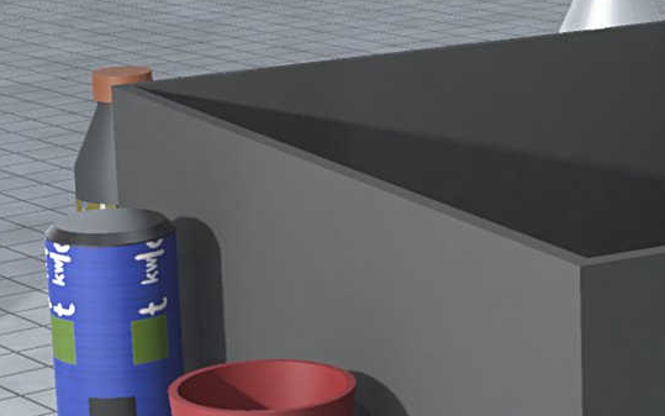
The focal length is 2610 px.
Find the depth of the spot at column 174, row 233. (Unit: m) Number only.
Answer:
1.061
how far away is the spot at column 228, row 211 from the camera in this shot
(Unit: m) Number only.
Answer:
1.062
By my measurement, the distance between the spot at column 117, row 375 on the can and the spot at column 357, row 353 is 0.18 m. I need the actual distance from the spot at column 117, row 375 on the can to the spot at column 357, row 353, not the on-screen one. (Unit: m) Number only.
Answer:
0.18
